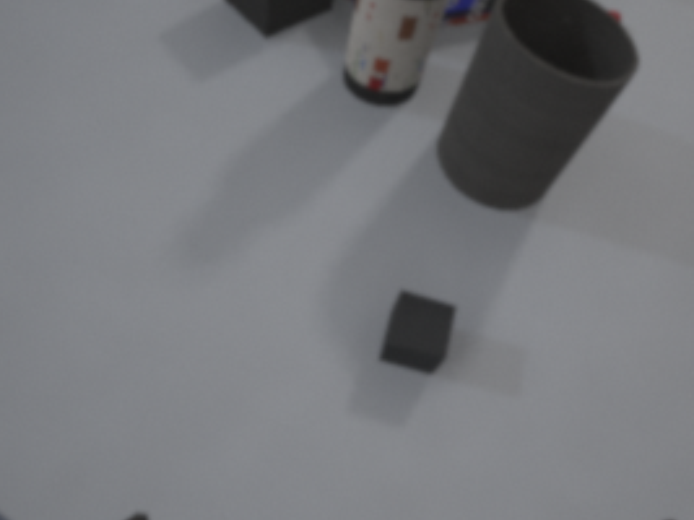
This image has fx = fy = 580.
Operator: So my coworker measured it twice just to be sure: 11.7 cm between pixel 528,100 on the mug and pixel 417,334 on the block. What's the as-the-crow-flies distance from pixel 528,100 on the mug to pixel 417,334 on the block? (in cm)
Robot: 11.7
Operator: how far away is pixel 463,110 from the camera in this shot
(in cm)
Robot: 28.6
